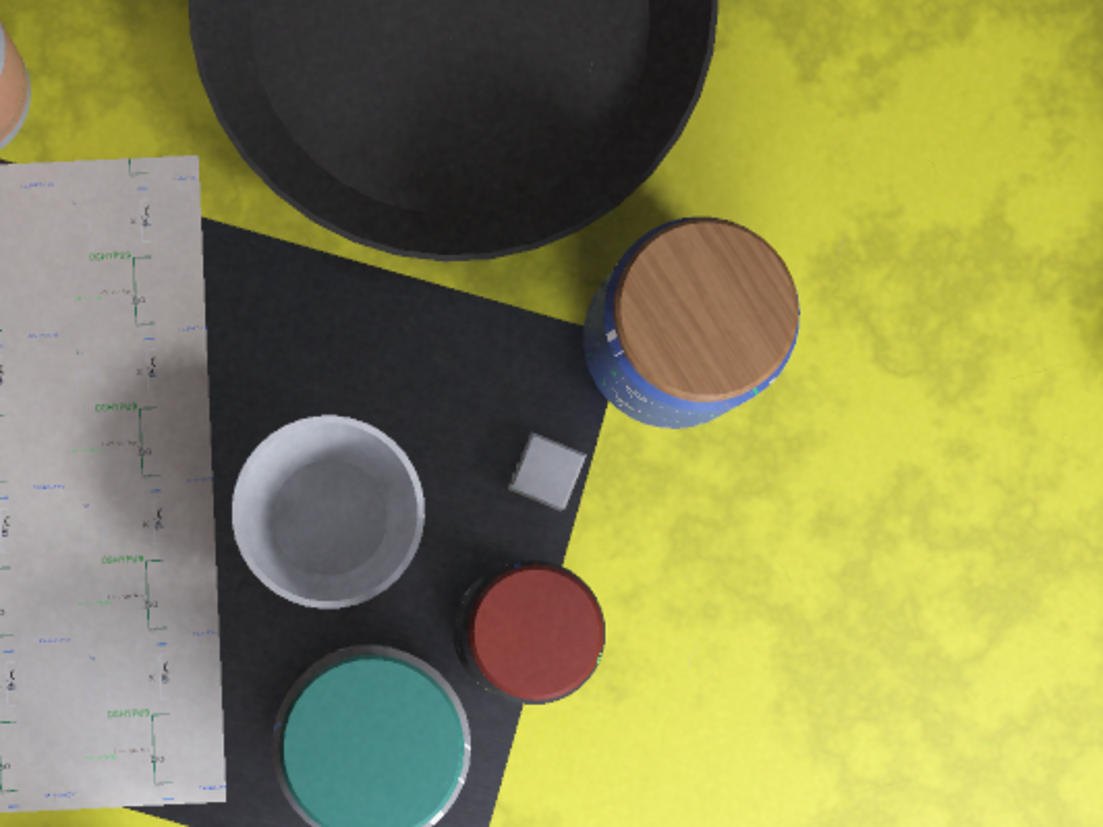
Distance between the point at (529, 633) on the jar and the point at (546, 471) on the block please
Approximately 0.13 metres
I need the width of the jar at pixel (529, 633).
Approximately 0.06 metres
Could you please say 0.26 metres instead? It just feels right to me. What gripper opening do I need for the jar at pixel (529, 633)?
Approximately 0.06 metres
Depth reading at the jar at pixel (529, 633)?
Approximately 1.25 metres
